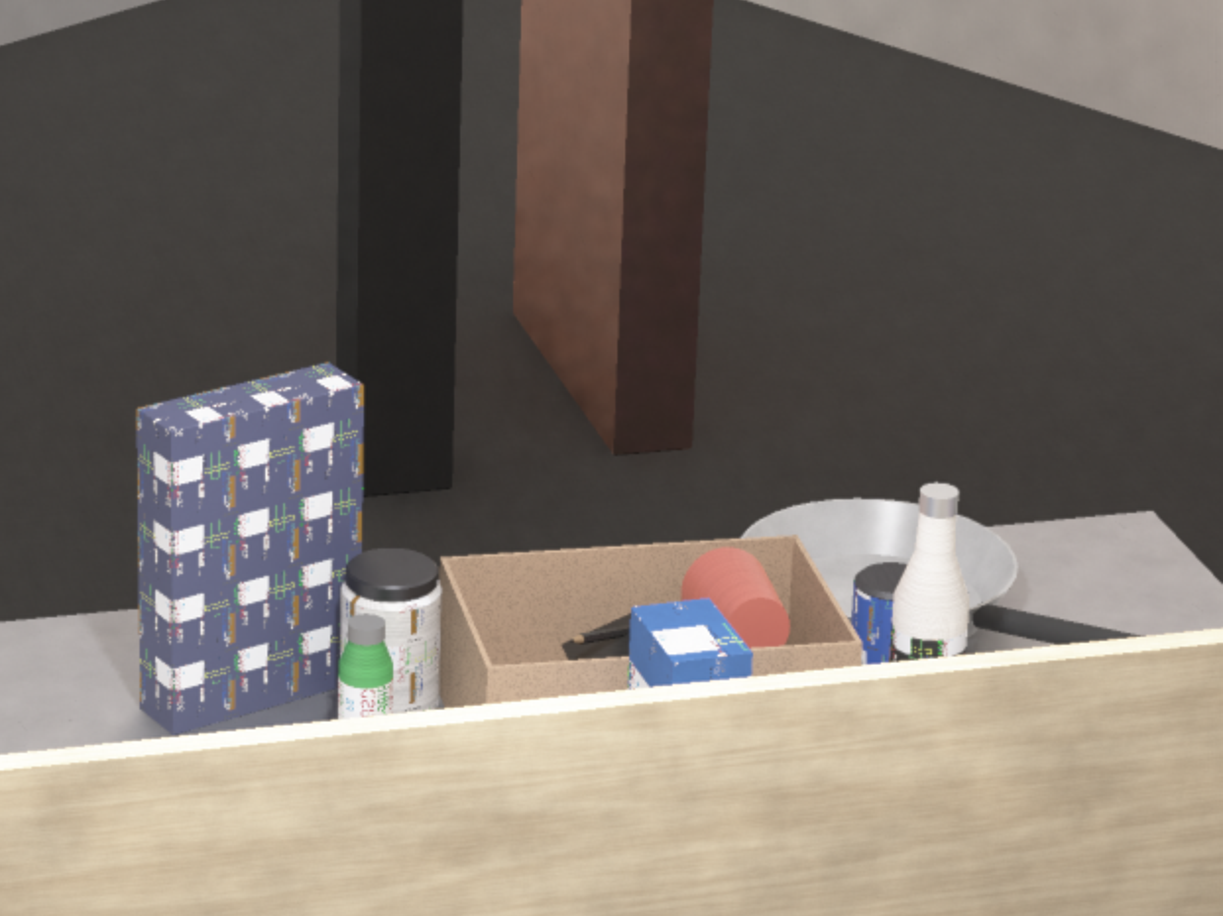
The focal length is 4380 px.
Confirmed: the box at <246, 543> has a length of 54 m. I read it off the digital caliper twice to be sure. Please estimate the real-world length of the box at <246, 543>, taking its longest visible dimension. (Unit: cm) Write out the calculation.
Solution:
54 m can't be right, so I'll go by the picture.
Depth ≈ 352.3 cm
Endpoints: (250, 382), (250, 712)
Size in pixels = 712 − 382 = 330 px
Actual size = depth × size in pixels / focal length = 352.3 × 330 / 4380 = 26.5 cm
